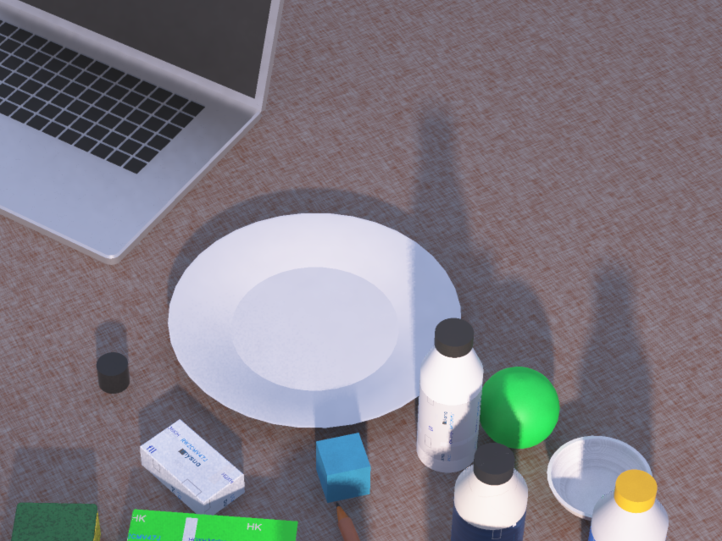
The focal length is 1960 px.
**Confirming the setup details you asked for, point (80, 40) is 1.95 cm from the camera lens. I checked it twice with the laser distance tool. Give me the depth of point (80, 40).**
That 1.95 cm doesn't fit this picture. I'd estimate 1.95 m.

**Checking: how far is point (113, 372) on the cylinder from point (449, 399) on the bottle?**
0.3 m

